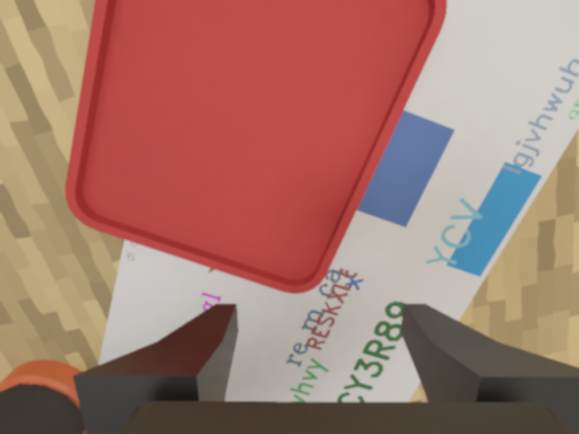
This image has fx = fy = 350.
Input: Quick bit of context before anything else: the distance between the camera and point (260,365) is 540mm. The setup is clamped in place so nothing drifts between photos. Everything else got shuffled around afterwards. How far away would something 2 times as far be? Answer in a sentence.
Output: That comes to 1080mm.
